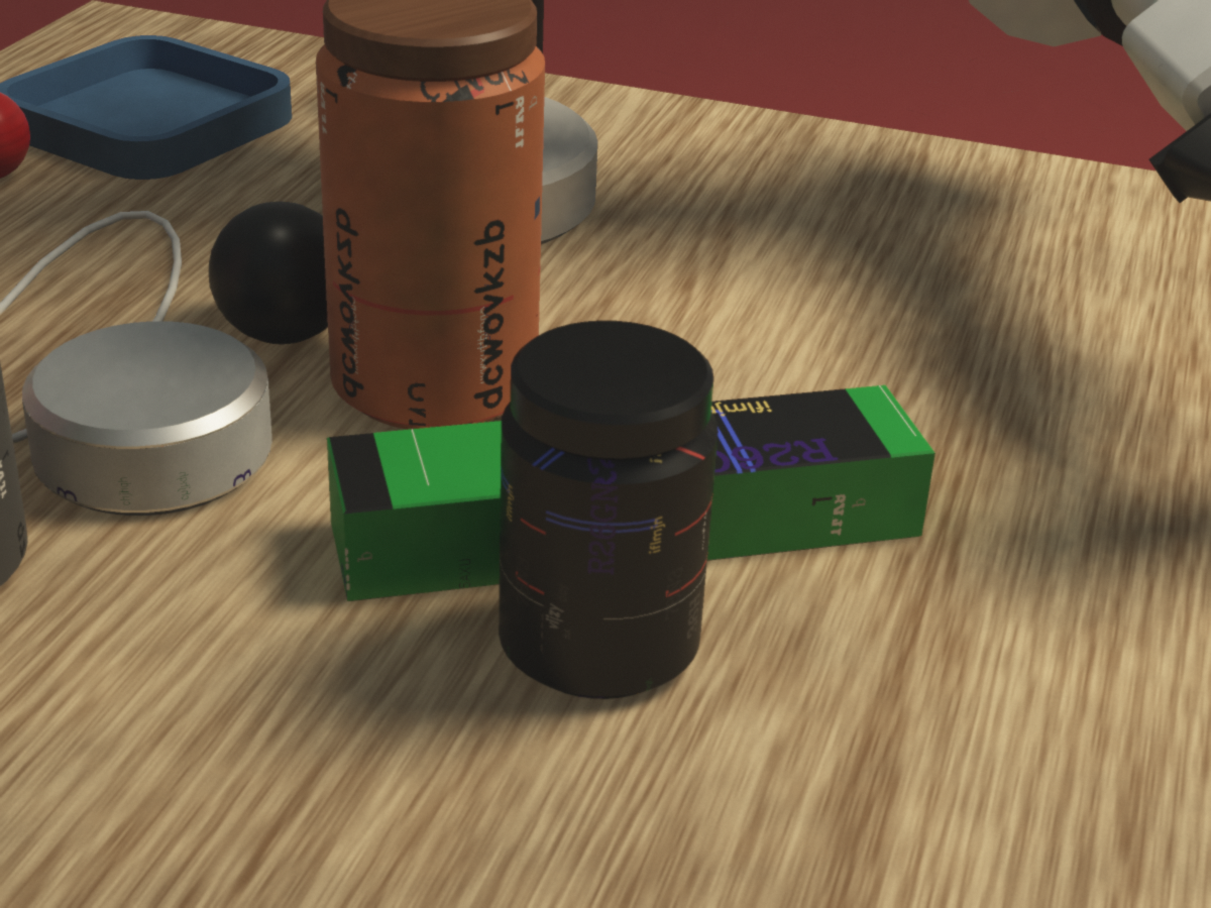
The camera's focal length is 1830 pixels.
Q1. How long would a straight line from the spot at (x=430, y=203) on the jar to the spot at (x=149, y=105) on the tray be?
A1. 363 mm

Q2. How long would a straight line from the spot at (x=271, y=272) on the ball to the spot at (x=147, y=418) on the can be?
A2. 103 mm

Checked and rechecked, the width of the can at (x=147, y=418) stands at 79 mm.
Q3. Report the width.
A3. 79 mm

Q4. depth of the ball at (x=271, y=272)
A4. 672 mm

